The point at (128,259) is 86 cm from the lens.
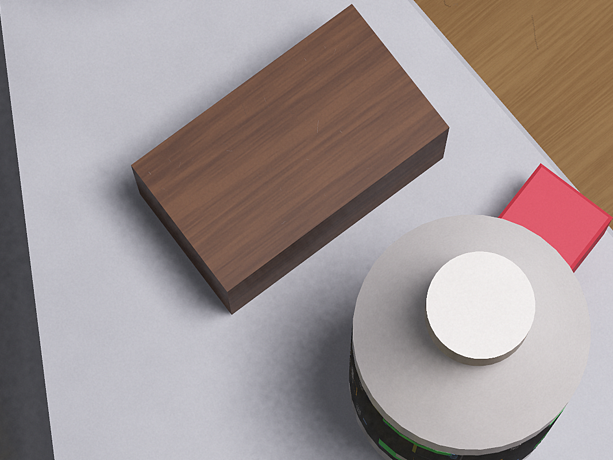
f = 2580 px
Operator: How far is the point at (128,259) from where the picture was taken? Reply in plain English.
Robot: Using the given value, 86 cm.
